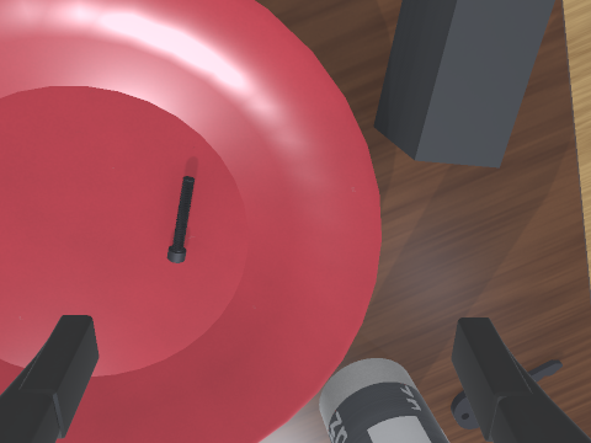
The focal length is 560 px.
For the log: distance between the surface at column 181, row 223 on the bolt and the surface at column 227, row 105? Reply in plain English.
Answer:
Straight-line distance, the surface at column 181, row 223 on the bolt to the surface at column 227, row 105: 4.2 centimetres.
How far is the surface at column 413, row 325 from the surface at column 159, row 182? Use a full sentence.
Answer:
The vector from the surface at column 413, row 325 to the surface at column 159, row 182 has a length of 12.3 centimetres.
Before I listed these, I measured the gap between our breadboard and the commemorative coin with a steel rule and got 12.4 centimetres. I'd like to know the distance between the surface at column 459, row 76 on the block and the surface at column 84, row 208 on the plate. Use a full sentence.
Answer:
As the crow flies, the surface at column 459, row 76 on the block to the surface at column 84, row 208 on the plate is 12.1 centimetres.
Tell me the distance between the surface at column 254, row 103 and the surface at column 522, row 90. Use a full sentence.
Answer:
From the surface at column 254, row 103 to the surface at column 522, row 90 it is 7.7 centimetres.
